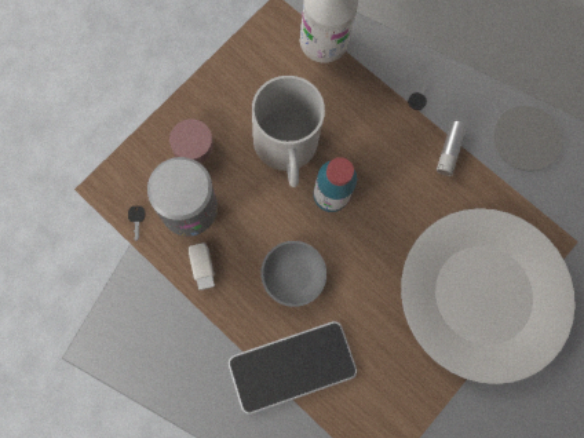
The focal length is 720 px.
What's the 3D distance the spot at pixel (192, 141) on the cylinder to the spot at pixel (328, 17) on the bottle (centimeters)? 23.1
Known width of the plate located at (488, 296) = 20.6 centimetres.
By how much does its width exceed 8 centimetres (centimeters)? 12.6
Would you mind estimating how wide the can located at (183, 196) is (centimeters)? 6.9
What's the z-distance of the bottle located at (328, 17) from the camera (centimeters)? 85.6
